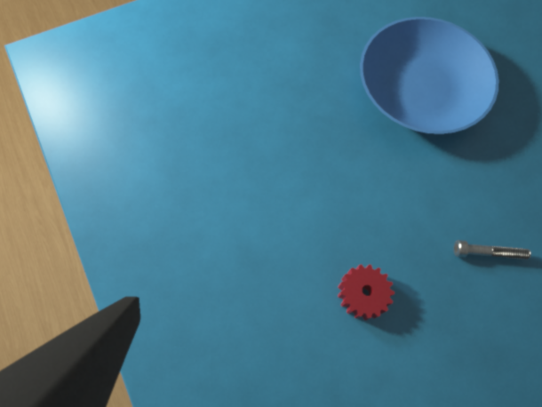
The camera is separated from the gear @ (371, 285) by 414 mm.
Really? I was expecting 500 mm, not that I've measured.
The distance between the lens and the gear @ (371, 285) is 414 mm.
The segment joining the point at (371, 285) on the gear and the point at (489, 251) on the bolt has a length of 114 mm.
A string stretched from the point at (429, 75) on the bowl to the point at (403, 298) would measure 239 mm.
